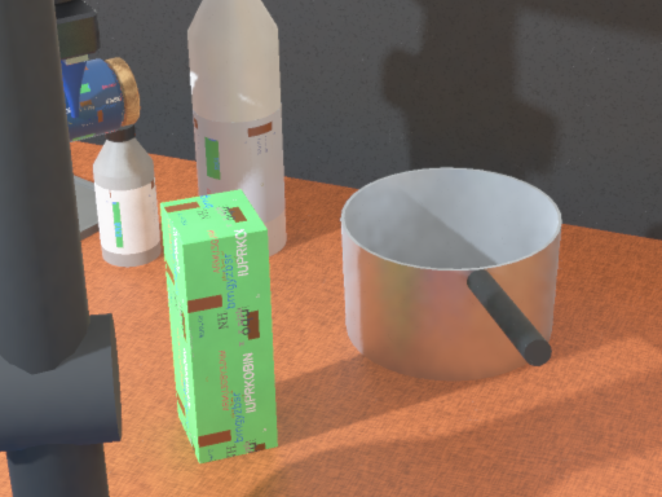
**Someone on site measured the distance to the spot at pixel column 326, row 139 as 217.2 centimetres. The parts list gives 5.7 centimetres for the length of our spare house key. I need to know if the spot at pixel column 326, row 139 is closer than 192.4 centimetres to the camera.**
No.

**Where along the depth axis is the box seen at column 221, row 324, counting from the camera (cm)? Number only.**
142.5

